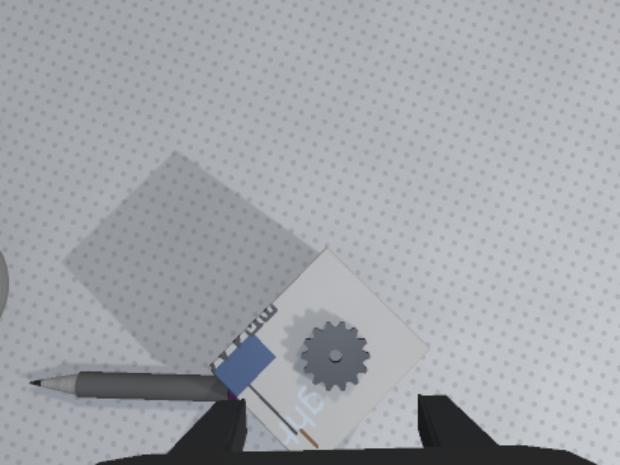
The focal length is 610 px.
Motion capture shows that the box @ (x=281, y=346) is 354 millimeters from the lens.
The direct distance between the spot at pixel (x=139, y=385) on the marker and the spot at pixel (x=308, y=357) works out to 173 millimeters.
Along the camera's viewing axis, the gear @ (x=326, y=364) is 341 millimeters out.
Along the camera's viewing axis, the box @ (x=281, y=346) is 354 millimeters out.
